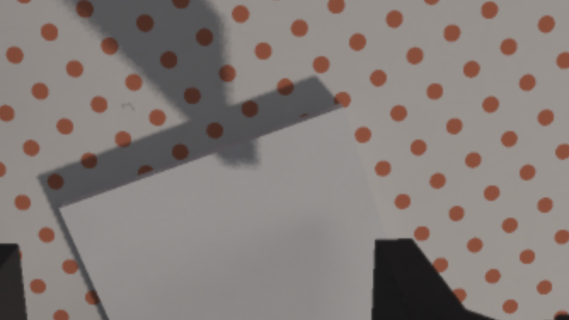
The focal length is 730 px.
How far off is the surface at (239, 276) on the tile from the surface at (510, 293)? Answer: approx 6.7 centimetres
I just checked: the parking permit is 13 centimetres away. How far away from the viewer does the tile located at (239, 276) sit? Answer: That's 16.8 centimetres.
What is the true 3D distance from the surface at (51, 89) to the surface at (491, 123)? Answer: Somewhere around 10 centimetres.
